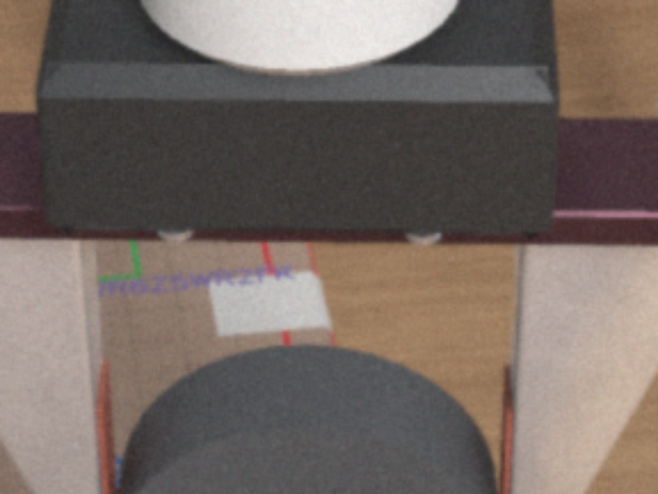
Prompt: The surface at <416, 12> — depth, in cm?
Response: 36 centimeters

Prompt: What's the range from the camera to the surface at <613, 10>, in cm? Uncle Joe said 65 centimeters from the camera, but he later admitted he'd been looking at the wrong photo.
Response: 205 centimeters

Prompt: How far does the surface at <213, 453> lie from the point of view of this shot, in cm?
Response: 42 centimeters

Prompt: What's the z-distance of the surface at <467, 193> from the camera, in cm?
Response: 38 centimeters

